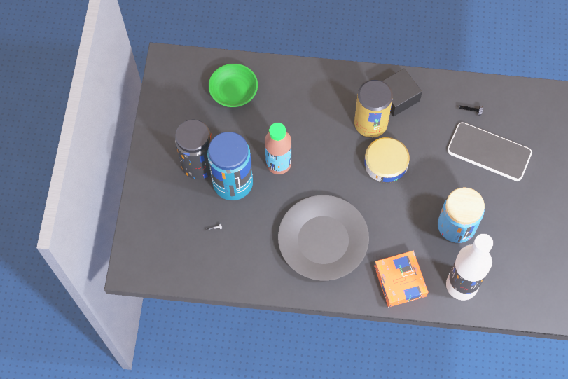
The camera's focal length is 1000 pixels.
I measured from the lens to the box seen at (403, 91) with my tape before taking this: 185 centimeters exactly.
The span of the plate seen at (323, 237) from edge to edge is 16 centimeters.
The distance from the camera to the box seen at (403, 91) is 185 centimeters.
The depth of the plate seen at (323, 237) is 178 centimeters.
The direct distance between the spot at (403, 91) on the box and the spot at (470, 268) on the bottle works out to 40 centimeters.
